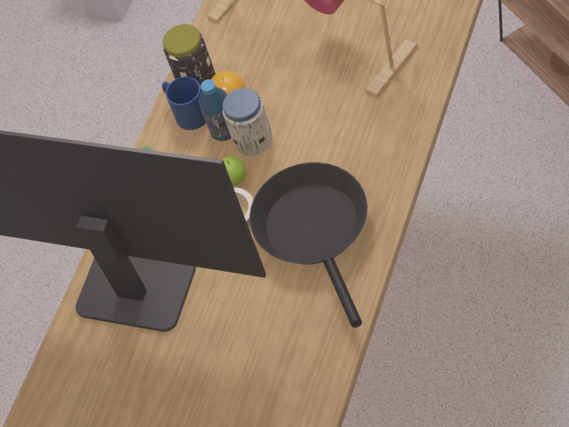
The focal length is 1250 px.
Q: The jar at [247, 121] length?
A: 0.15 metres
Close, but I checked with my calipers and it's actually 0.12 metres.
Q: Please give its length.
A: 0.12 metres
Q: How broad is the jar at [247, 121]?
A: 0.07 metres
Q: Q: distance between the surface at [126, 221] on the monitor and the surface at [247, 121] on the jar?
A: 0.32 metres
